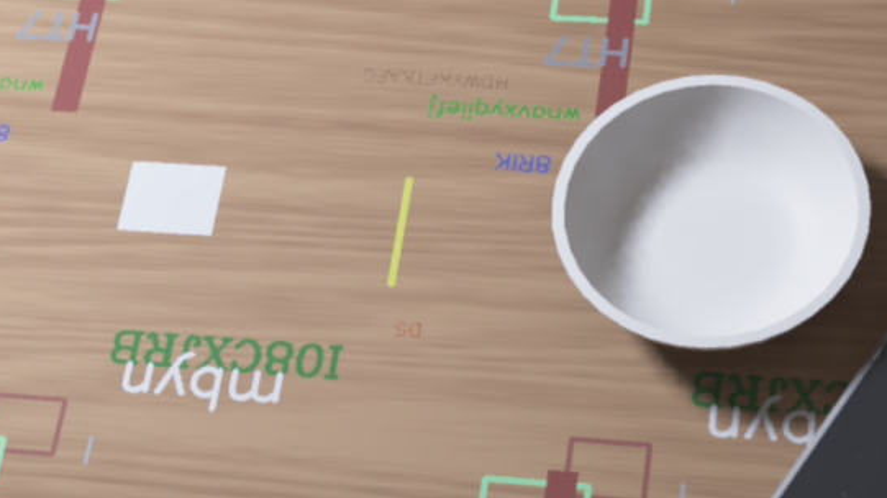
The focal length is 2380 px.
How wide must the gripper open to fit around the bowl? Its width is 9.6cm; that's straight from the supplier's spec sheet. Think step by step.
Physical span = 9.6 cm (as stated)
Answer: 9.6 cm
